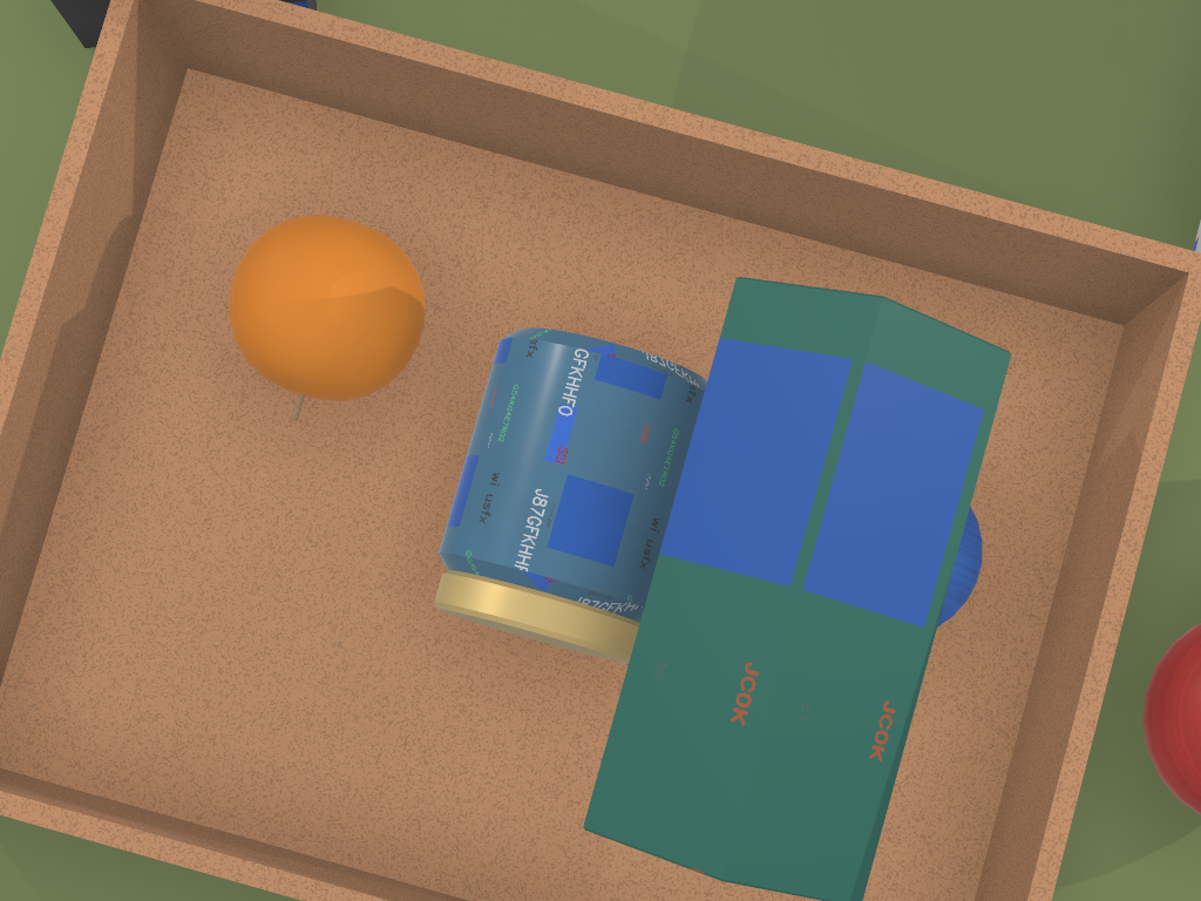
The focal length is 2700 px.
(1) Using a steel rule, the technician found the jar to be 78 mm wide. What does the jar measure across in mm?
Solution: 78
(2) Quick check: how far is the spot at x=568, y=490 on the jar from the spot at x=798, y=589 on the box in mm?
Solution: 105
